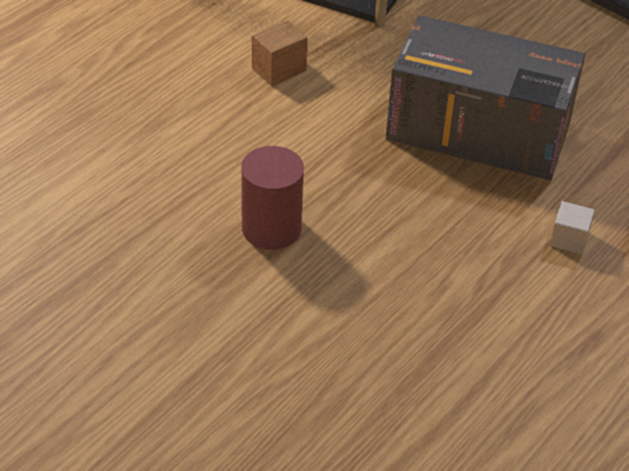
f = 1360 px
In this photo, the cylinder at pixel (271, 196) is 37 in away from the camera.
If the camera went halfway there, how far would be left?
Going by the figure you gave, it's 18.5 in.
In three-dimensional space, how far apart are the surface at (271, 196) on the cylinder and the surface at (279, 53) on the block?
7.4 in
